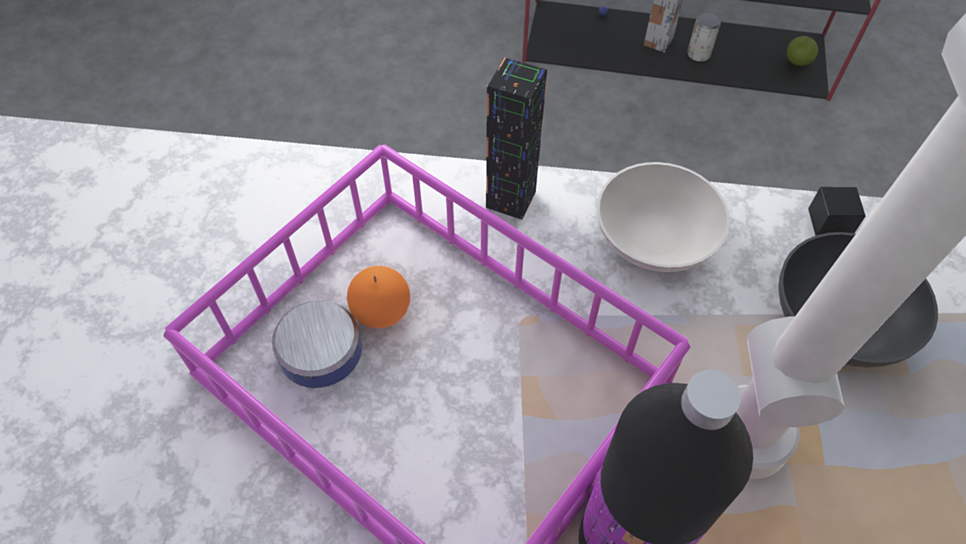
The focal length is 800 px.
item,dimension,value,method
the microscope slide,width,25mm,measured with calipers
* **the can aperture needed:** 83mm.
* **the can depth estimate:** 775mm.
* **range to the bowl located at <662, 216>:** 902mm.
